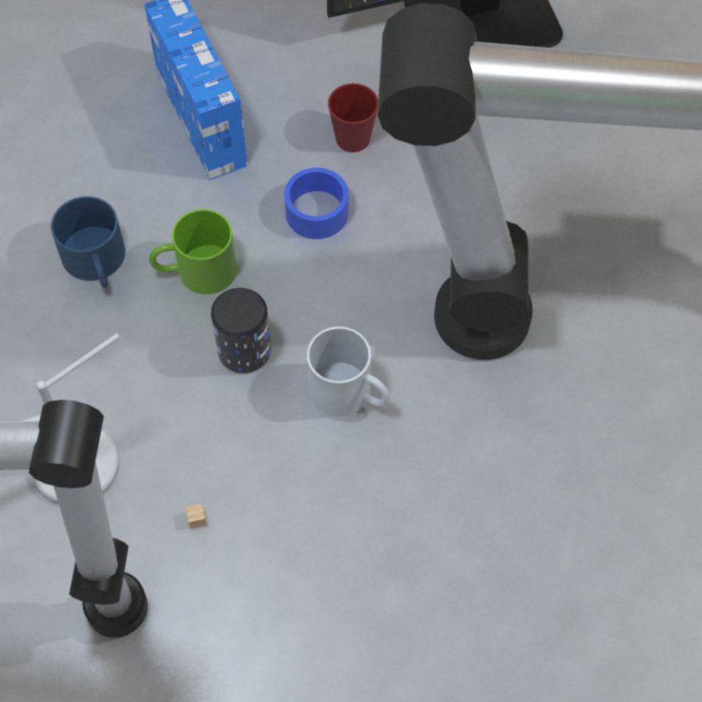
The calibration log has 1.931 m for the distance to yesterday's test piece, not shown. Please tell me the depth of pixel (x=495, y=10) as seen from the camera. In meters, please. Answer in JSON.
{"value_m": 2.17}
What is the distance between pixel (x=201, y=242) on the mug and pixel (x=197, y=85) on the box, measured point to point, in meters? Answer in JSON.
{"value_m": 0.22}
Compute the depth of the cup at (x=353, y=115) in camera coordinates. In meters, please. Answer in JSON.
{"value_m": 2.05}
